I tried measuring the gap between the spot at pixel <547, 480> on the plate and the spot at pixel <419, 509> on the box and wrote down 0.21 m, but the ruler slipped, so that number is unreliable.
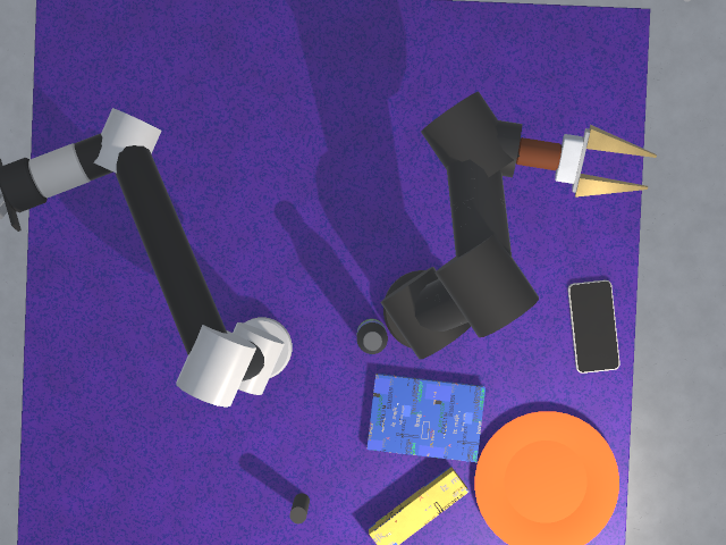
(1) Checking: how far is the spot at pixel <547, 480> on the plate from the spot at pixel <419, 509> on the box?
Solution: 0.24 m.
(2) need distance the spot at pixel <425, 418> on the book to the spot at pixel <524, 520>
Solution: 0.26 m.
